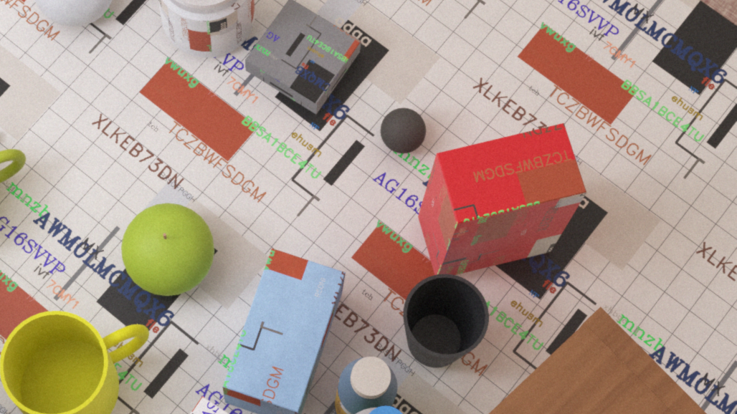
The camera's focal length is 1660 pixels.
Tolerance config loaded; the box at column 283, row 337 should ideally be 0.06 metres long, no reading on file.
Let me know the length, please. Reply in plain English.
The true length of the box at column 283, row 337, not its pixel size, is 0.13 metres.
